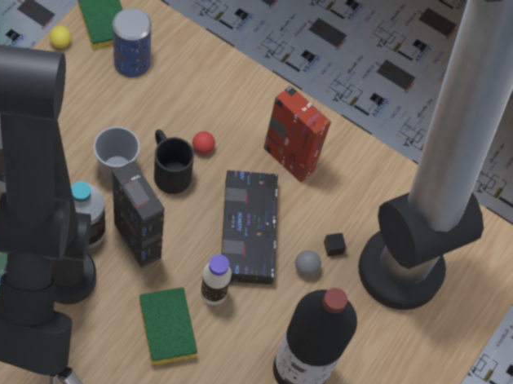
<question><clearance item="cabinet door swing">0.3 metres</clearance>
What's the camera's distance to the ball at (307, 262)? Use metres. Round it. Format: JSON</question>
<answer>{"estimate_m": 1.6}</answer>
